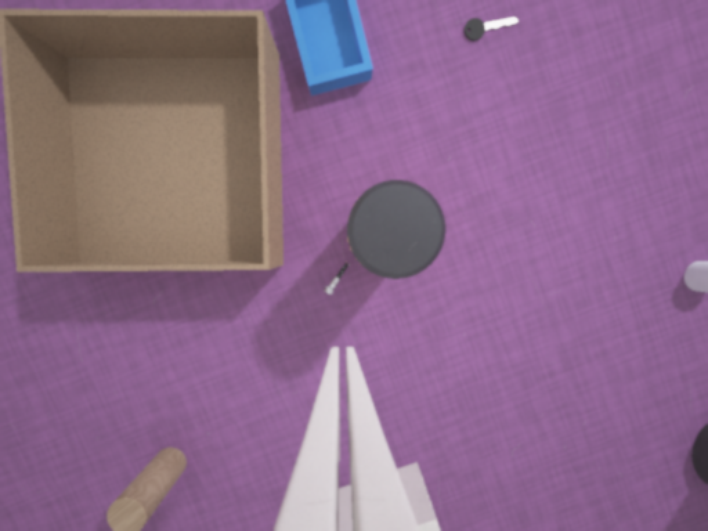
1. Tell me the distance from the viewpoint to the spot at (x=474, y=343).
0.343 meters
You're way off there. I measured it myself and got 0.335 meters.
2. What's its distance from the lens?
0.335 meters
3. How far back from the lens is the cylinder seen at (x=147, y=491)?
0.28 meters
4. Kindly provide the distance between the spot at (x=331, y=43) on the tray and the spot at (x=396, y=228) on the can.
0.221 meters
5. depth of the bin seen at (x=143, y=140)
0.313 meters
